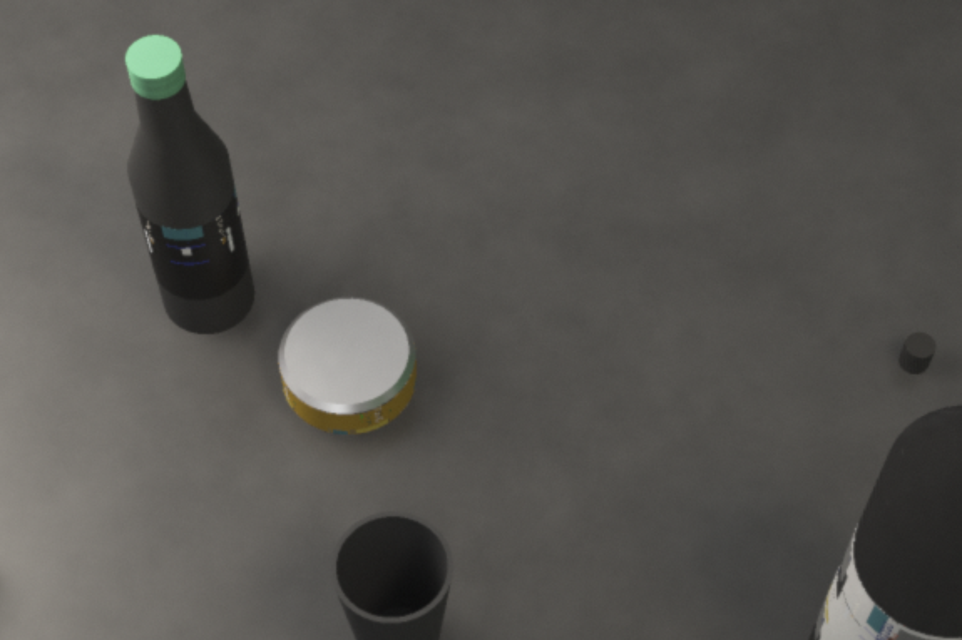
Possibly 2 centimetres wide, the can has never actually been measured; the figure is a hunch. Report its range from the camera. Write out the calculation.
Physical size ≈ 8.3 cm
Endpoints: (280, 365), (415, 365)
Size in the image = 415 - 280 = 135 px
Focal length ≈ 1810 px
Depth = focal length * physical size / size in the image = 1810 * 8.3 / 135 = 111.3 cm
